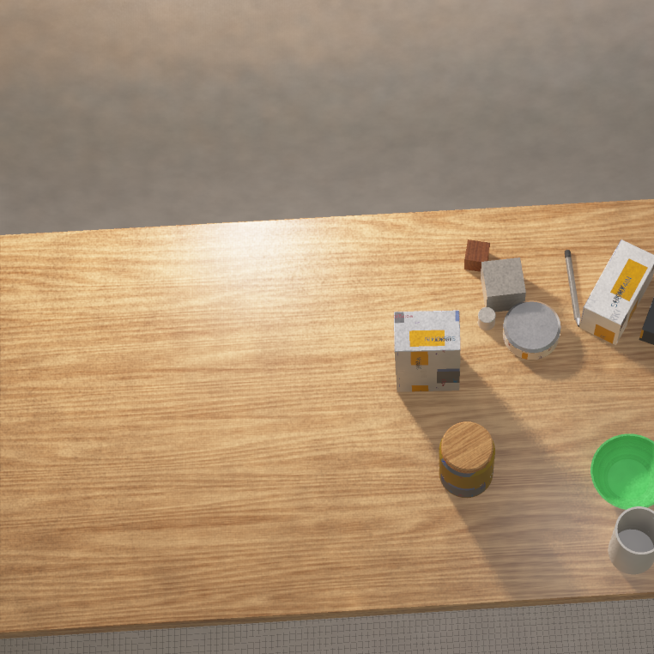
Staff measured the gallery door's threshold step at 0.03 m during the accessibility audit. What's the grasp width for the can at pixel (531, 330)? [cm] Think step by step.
Distance ≈ 244.3 cm
Edges: (503, 330), (560, 330)
Apparent size = 560 − 503 = 57 px
Focal length ≈ 1660 px
Actual size = distance × apparent size / focal length = 244.3 × 57 / 1660 = 8.4 cm
